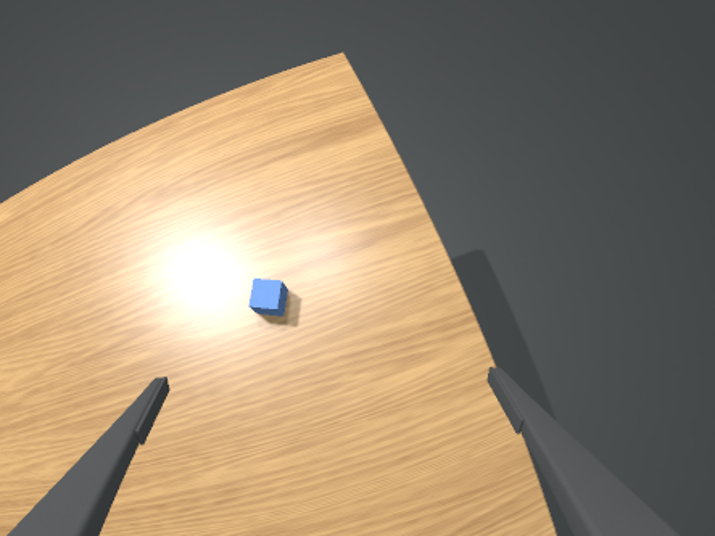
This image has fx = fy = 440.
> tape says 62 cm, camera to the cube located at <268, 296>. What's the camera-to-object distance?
62 cm
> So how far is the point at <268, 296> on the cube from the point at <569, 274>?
roughly 125.4 cm
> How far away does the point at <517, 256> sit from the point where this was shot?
roughly 152 cm
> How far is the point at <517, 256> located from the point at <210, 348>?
roughly 120.6 cm
